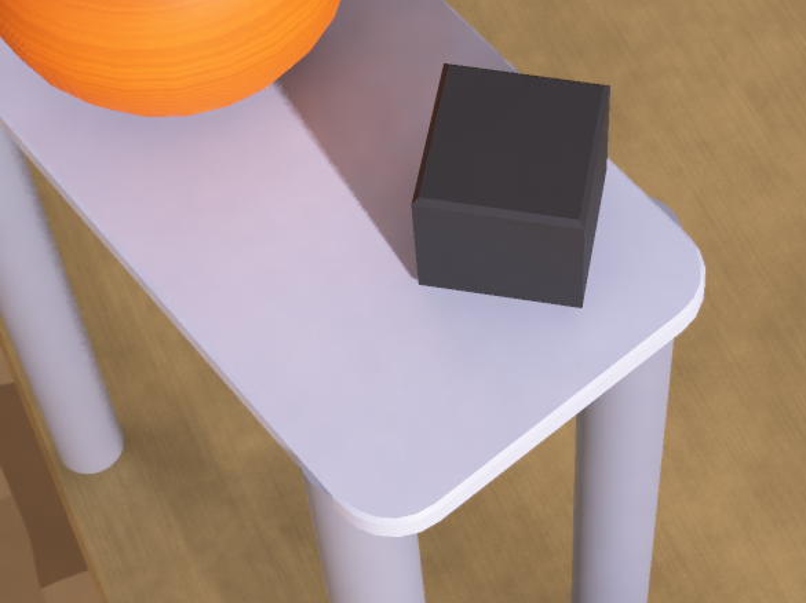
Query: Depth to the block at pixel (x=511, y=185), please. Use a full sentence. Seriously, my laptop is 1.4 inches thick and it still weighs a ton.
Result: The scene depth at the block at pixel (x=511, y=185) is 18.1 inches.
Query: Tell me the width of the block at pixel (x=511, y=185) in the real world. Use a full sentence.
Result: Measured across, the block at pixel (x=511, y=185) comes to 1.5 inches.
